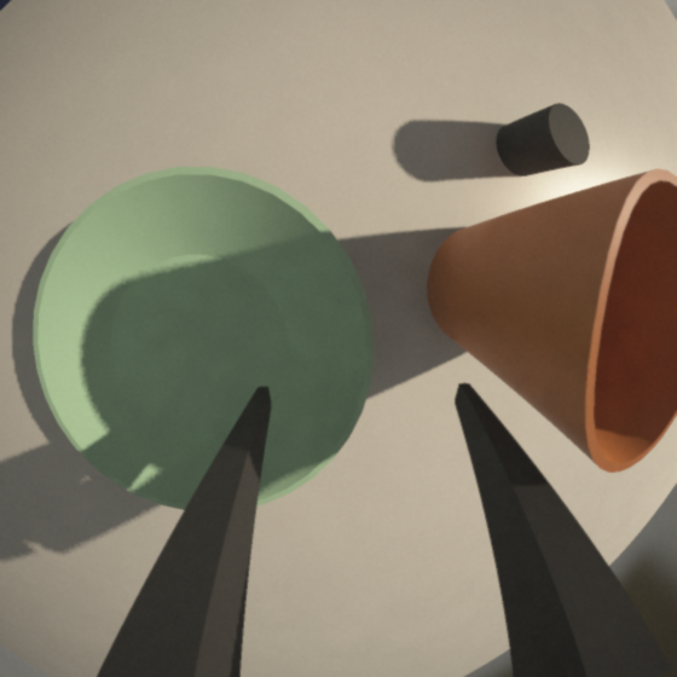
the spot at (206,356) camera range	135 mm
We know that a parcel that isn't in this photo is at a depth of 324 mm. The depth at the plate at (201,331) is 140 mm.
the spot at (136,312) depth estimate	132 mm
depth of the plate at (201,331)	140 mm
